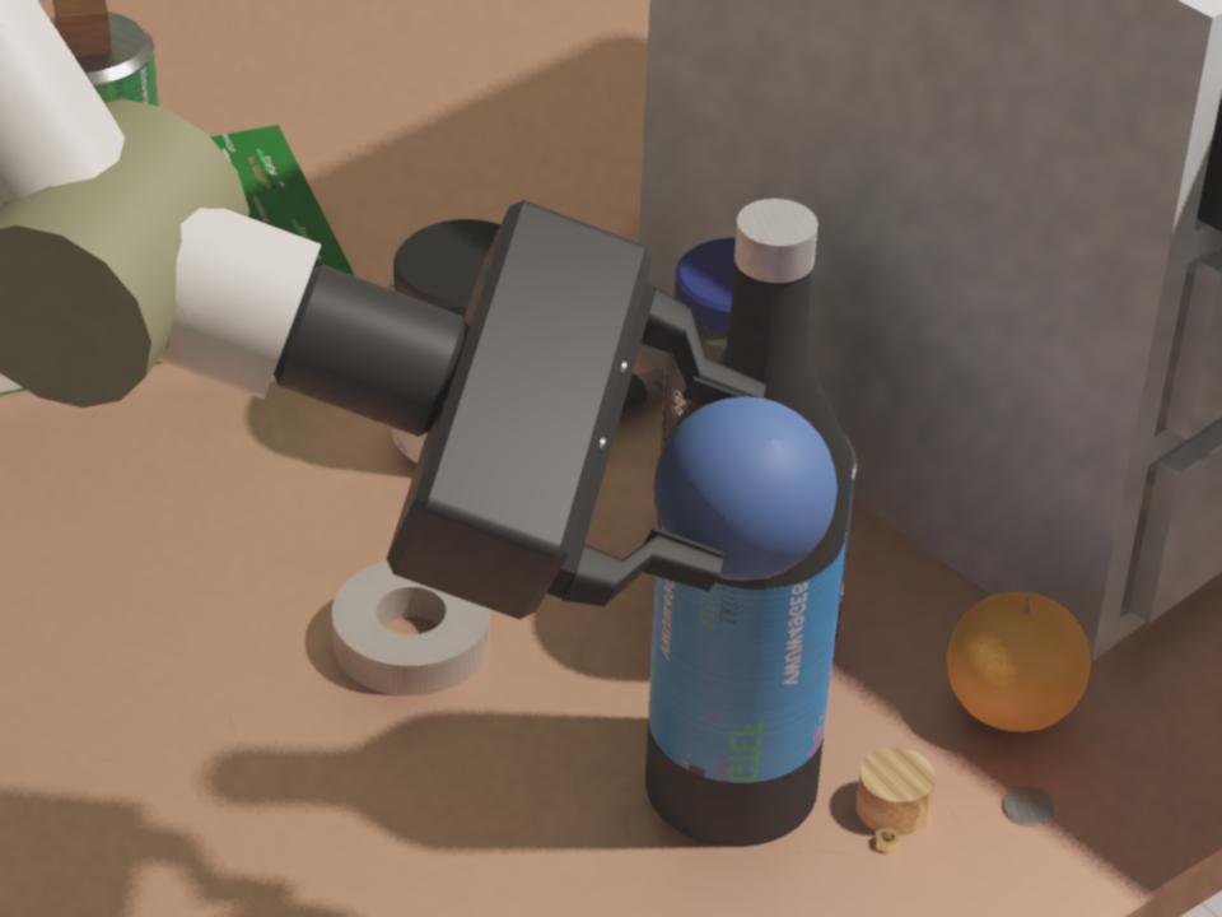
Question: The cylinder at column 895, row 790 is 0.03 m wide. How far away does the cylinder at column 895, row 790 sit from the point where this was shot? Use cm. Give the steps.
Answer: True span: about 3.0 cm (from the question)
Opposite edges: (858, 785), (932, 796)
Span in pixels = sqrt((932 - 858)^2 + (796 - 785)^2) = 75 px
Focal length: about 2940 px
Distance from the camera = focal length * true span / span in pixels = 2940 * 3.0 / 75 = 117.6 cm
